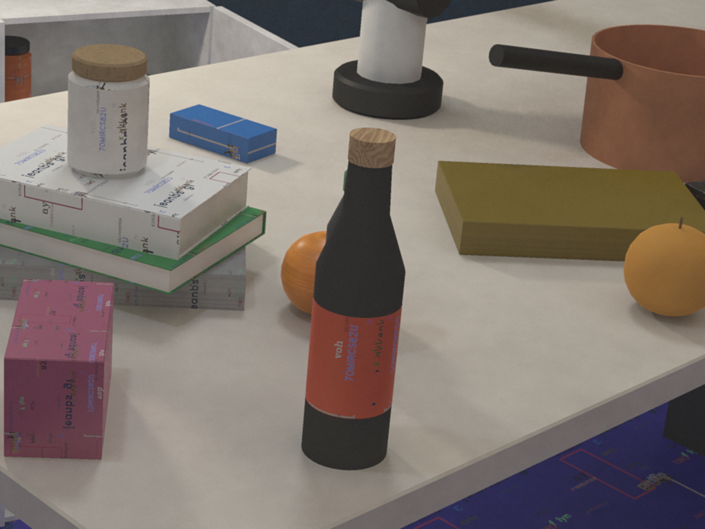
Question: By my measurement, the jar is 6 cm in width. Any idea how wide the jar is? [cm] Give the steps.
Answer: Physical size ~ 6.0 cm (from the question)
There's nothing to calculate: the width is 6.0 cm.
